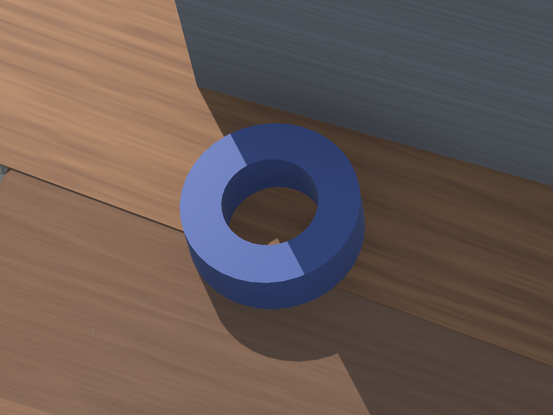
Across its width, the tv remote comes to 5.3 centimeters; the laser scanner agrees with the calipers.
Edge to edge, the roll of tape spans 5.9 centimeters.
